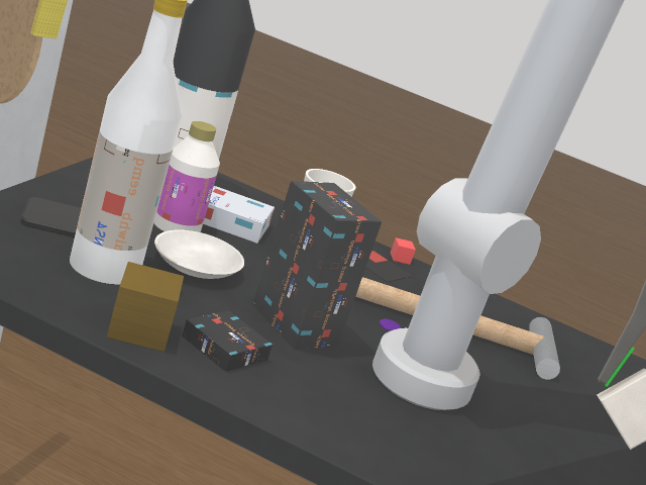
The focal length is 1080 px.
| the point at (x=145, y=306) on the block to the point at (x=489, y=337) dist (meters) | 0.445 |
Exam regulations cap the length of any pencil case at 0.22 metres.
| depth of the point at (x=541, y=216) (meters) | 4.524 |
